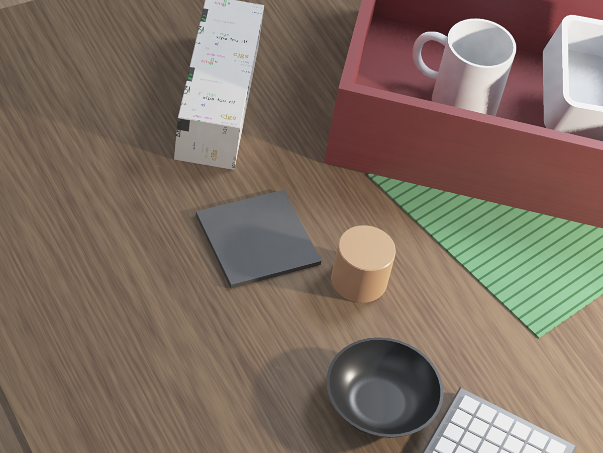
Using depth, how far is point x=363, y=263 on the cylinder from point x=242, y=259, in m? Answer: Roughly 0.13 m
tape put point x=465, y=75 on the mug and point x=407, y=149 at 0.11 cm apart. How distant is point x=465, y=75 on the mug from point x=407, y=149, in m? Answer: 0.11 cm can't be right. It looks like about 0.11 m.
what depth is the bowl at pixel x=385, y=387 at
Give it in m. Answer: Roughly 1.65 m
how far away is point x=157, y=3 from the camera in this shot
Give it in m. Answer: Roughly 1.96 m
